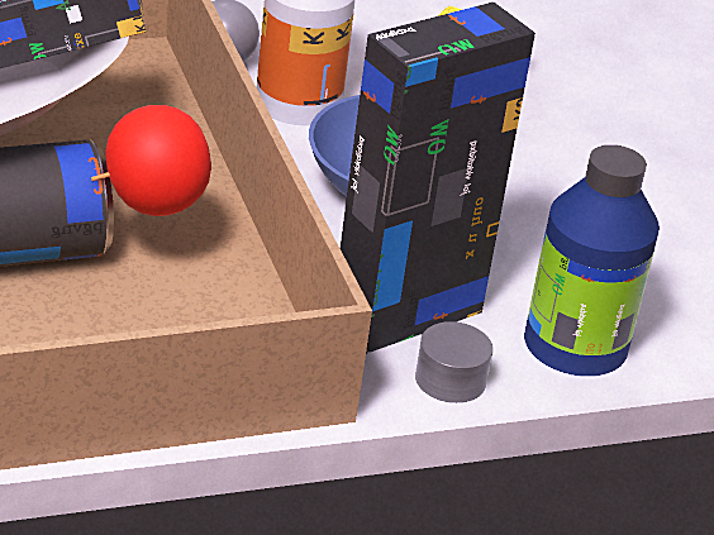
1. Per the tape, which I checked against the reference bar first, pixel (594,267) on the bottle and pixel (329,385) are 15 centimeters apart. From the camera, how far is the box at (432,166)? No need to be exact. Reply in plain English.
The camera is 98 centimeters from the box at (432,166).
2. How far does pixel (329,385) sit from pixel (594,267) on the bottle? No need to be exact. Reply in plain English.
I get 15 centimeters.
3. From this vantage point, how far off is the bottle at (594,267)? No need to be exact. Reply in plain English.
Depth: 100 centimeters.
